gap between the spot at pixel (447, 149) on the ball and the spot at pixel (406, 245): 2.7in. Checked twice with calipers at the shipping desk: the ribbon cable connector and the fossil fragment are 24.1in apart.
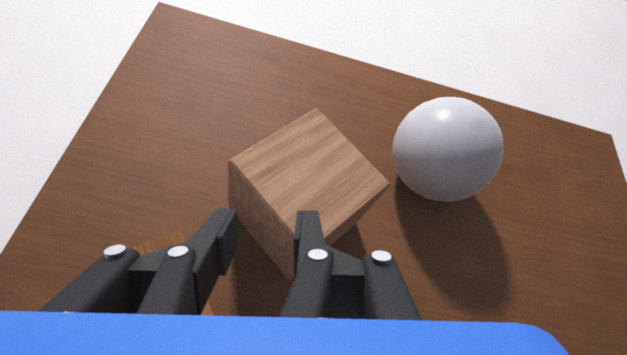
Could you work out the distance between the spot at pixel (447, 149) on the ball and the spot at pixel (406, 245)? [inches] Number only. 2.7
